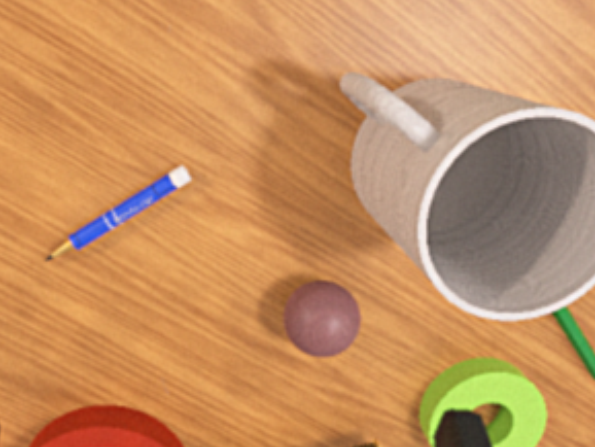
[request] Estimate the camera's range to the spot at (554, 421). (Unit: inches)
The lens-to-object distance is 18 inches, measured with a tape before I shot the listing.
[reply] 18 inches.
